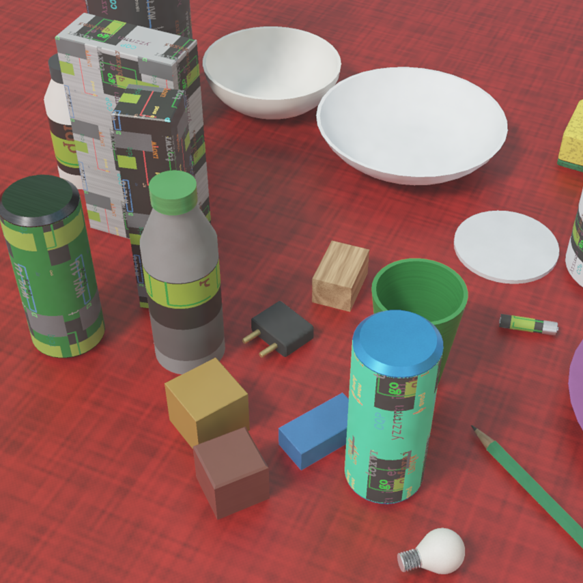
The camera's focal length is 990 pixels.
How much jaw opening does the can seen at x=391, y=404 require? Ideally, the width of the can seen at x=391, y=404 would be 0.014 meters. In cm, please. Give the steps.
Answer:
Depth ≈ 59.4 cm
Opposite edges: (349, 404), (433, 409)
Size in pixels = √((433 − 349)² + (409 − 404)²) = 84 px
Real size = depth × size in pixels / focal length = 59.4 × 84 / 990 = 5.0 cm
